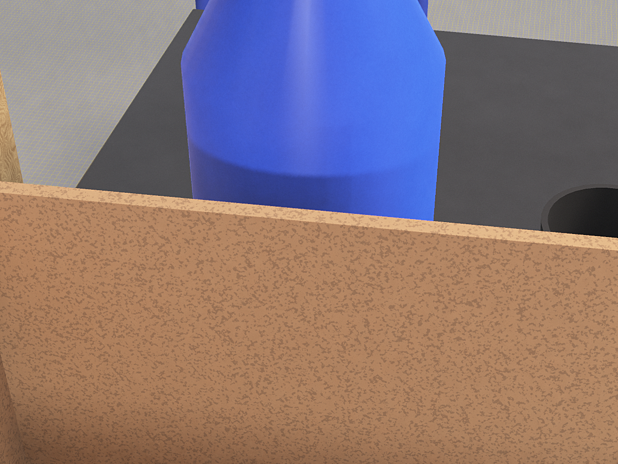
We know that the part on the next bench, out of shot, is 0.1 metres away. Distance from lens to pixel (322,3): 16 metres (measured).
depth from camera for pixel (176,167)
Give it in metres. 0.72 metres.
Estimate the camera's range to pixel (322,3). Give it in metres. It looks closer to 0.32 metres, so I'd double-check that 16 metres.
